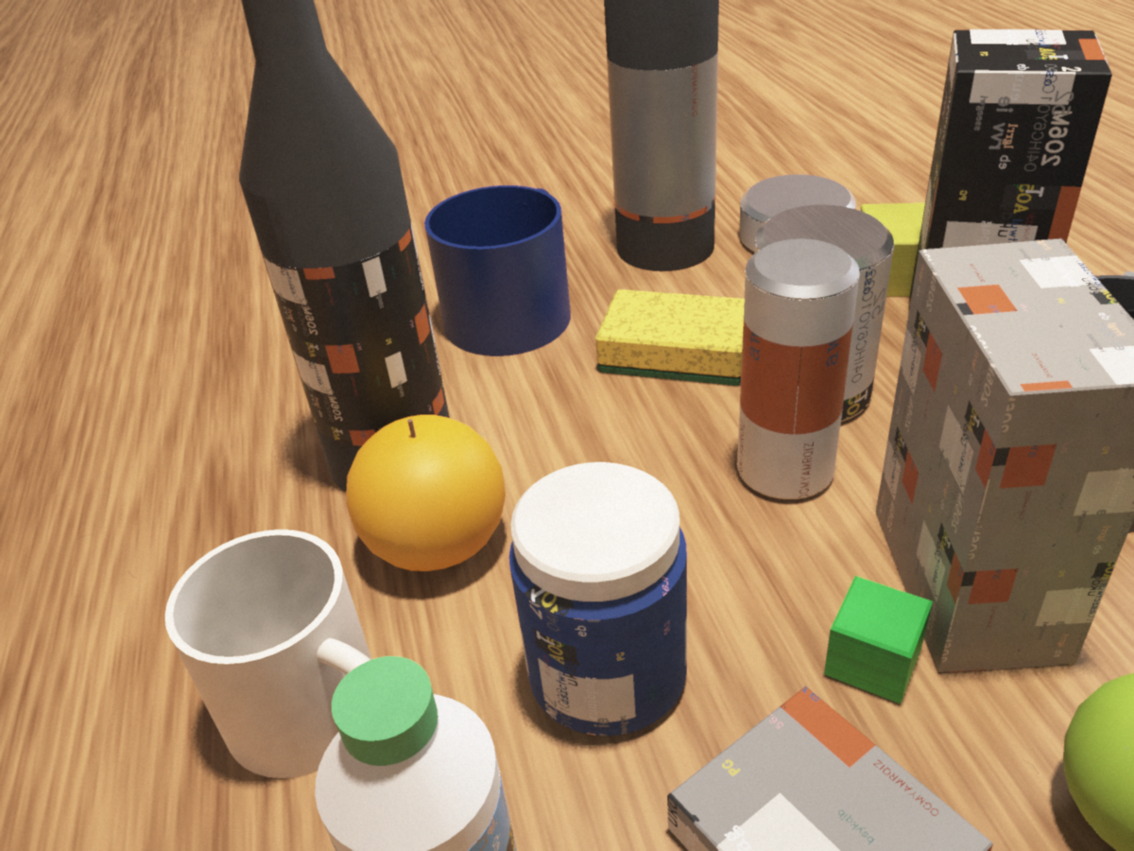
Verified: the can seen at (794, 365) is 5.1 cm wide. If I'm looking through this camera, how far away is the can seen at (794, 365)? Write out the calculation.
Real span = 5.1 cm (given)
Edges: (741, 366), (847, 371)
Span in pixels = sqrt((847 - 741)**2 + (371 - 366)**2) = 106 px
Focal length ~ 970 px
Distance = focal length * real span / span in pixels = 970 * 5.1 / 106 = 46.7 cm
